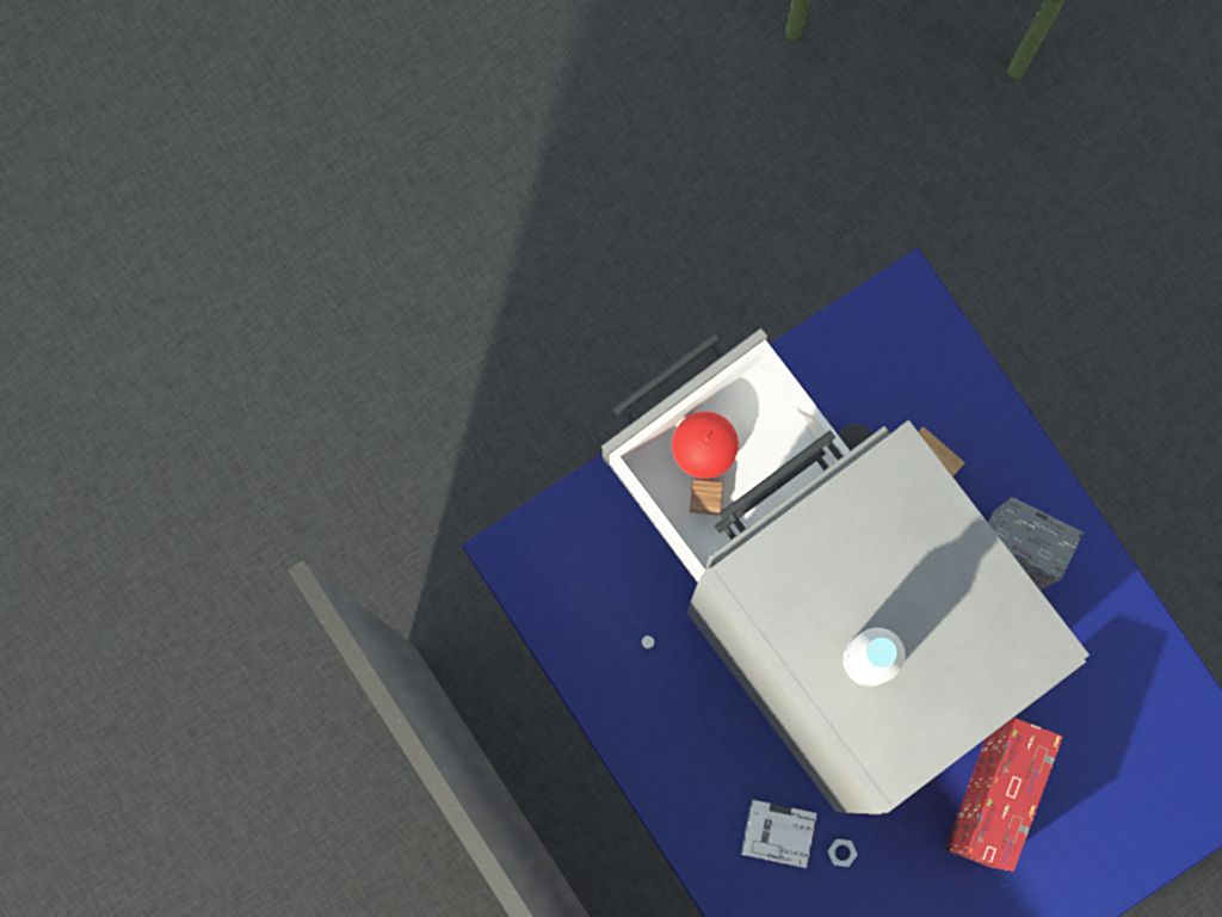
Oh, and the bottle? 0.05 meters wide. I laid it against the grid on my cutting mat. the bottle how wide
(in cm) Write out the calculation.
Real span = 5.0 cm, as given
Answer: 5.0 cm
